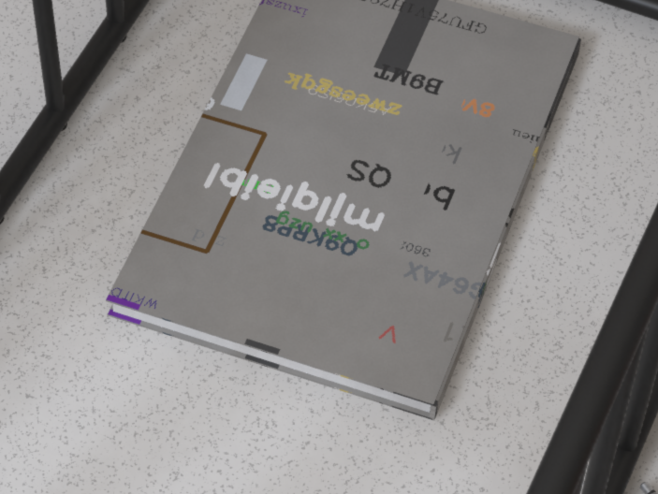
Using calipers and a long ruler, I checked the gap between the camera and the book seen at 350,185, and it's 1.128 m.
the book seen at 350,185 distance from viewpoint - 1.128 m
